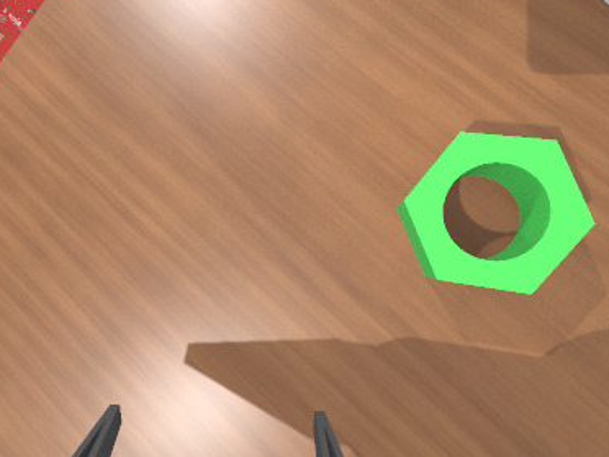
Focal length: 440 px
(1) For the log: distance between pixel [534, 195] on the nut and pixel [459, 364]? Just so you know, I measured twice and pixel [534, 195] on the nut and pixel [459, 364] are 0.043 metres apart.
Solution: I get 0.043 metres.
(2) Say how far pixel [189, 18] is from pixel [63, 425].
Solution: 0.124 metres
